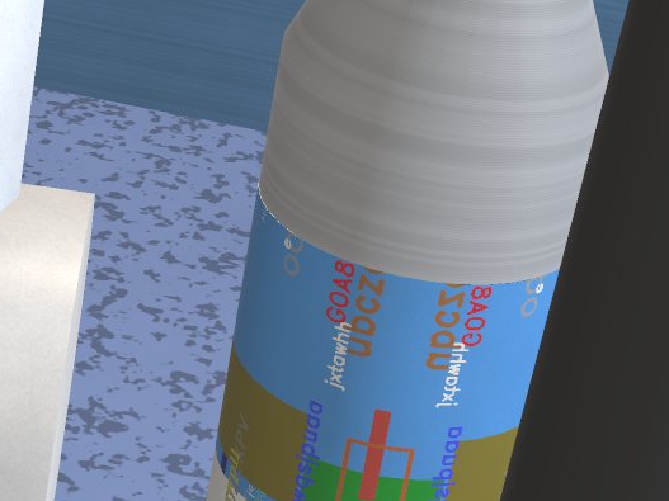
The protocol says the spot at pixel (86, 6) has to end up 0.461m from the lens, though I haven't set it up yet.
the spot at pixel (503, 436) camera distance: 0.542m
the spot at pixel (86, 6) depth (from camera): 1.198m
